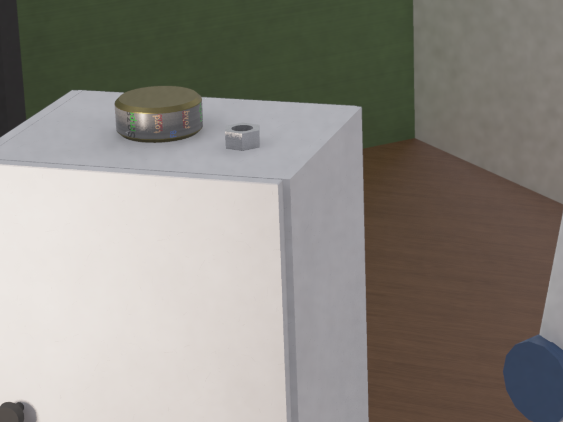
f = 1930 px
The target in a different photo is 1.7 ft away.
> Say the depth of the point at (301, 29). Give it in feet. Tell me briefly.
Its depth is about 19.6 ft.
